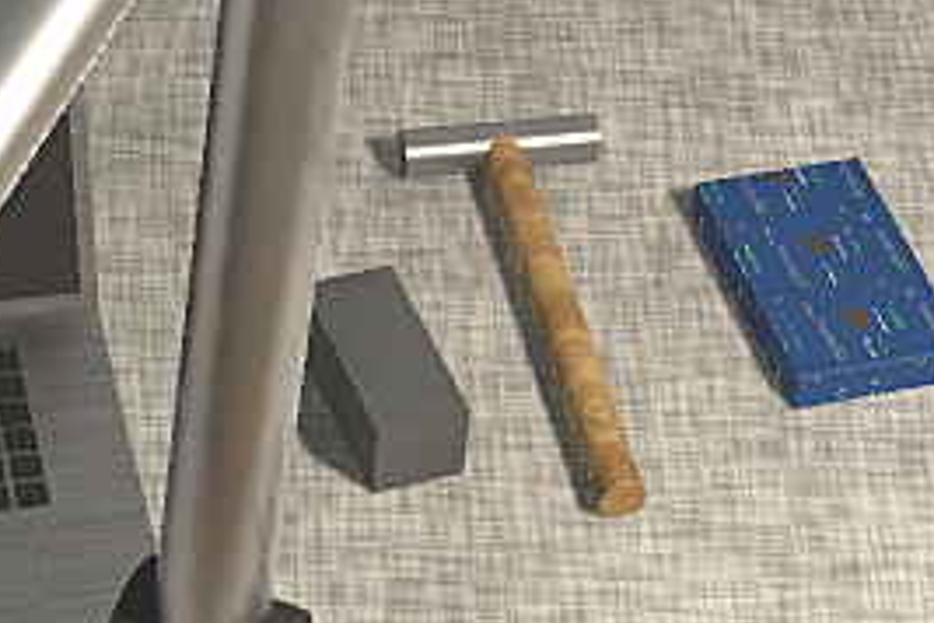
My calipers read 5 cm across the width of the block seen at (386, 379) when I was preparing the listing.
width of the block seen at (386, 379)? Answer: 5 cm
